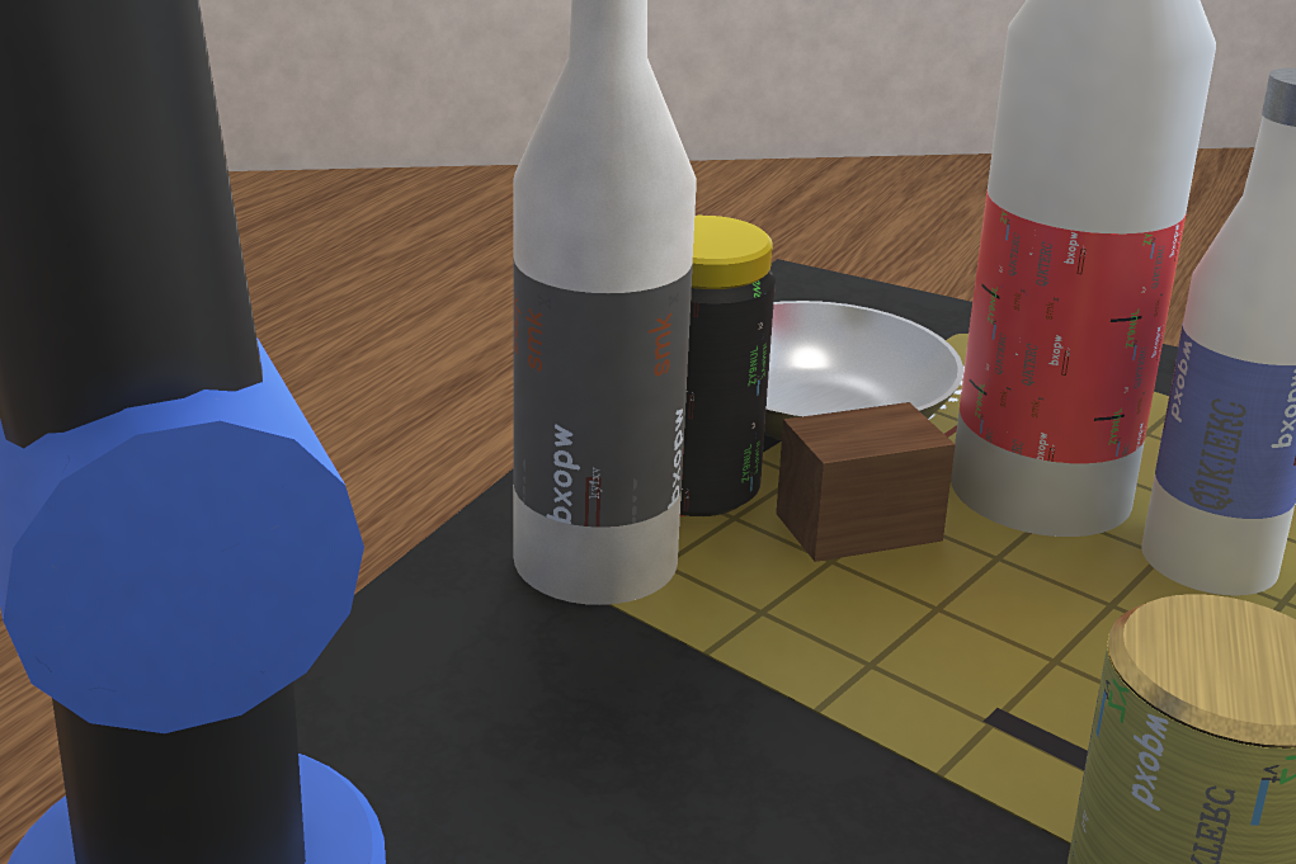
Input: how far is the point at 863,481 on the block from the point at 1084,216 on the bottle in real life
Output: They're about 6 inches apart.
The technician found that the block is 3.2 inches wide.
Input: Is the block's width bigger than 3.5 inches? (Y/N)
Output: N
